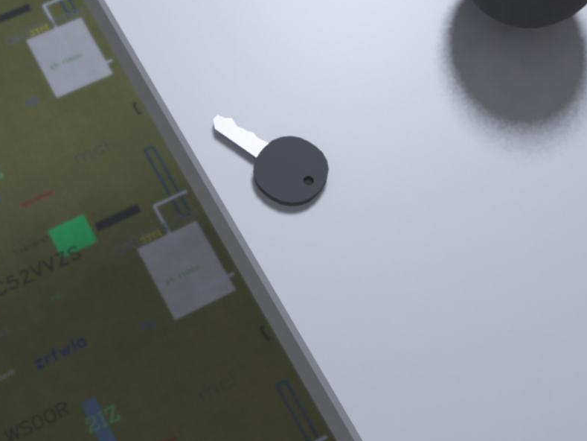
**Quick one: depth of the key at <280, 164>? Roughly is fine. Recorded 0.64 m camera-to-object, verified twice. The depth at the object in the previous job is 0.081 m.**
Depth: 0.64 m.

